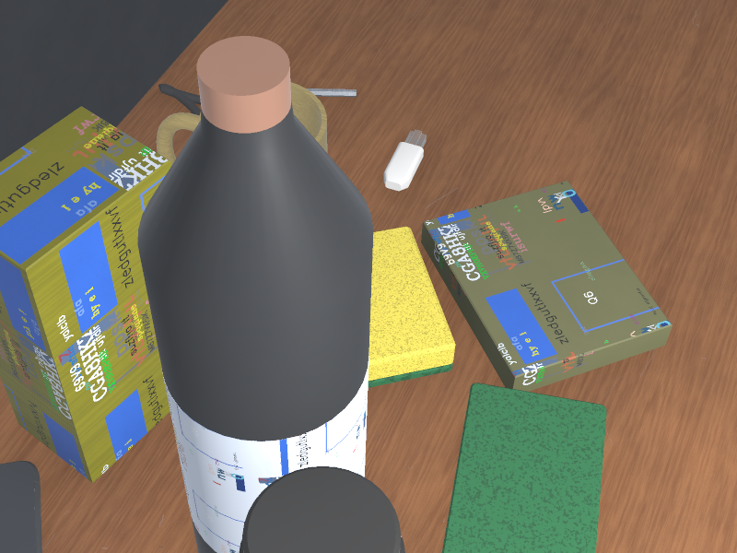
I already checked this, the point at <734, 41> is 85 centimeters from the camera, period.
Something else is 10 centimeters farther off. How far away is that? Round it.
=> That would be 95 centimeters.
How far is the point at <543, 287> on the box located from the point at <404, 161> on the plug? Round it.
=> It comes to 14 centimeters.
